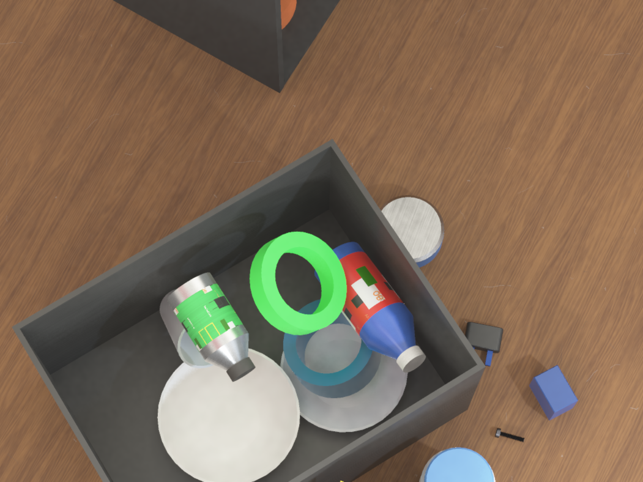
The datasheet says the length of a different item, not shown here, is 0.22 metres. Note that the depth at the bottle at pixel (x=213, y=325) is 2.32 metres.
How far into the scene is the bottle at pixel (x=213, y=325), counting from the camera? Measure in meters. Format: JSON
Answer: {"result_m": 2.32}
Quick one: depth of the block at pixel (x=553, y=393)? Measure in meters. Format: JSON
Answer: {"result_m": 2.46}
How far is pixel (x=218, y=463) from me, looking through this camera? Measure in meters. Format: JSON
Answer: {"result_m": 2.47}
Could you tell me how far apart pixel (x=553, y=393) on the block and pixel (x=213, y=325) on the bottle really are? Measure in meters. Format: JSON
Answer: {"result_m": 0.51}
